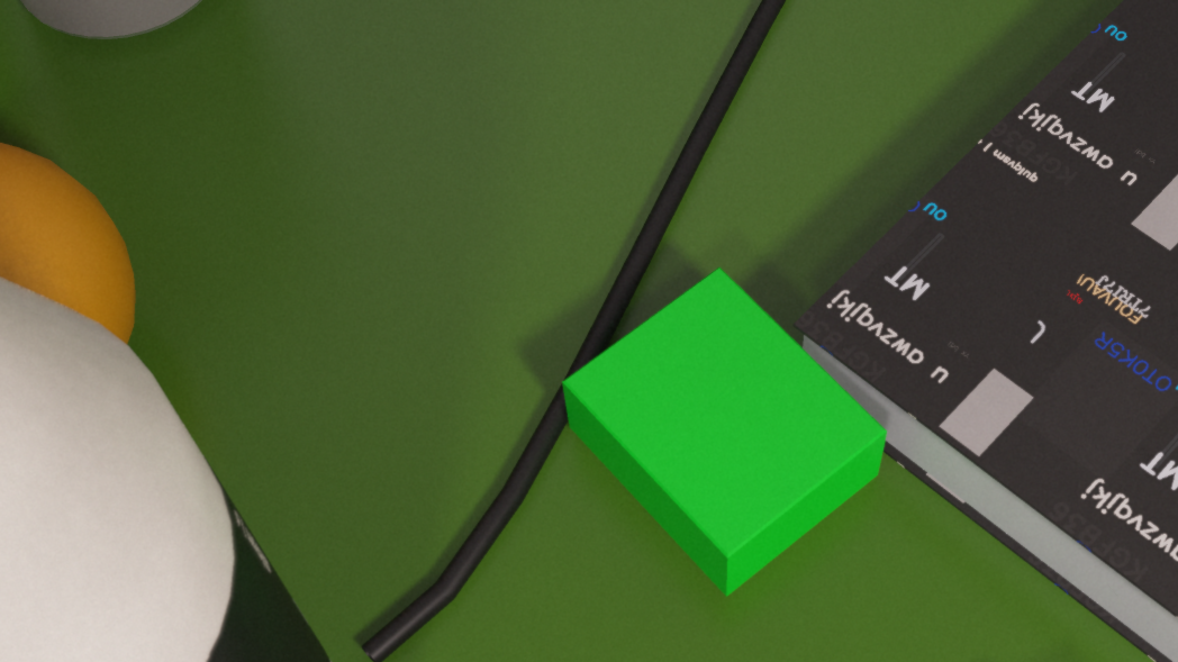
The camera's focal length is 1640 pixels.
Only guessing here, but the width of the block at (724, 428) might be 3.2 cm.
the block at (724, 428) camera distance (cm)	32.6
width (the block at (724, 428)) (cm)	5.4
